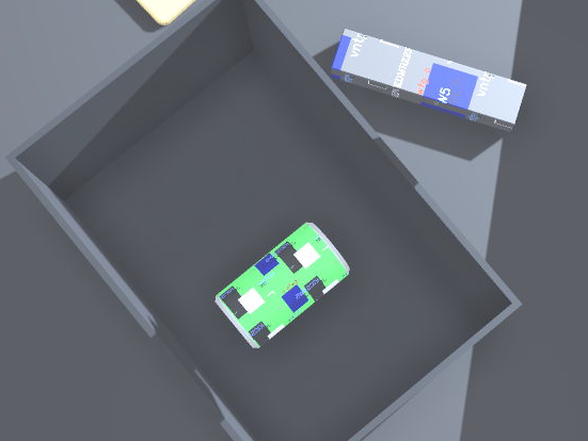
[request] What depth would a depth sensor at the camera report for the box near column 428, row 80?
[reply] 1.41m
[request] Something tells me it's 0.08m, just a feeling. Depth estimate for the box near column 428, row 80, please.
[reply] 1.41m
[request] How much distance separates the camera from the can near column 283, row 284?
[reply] 1.35m
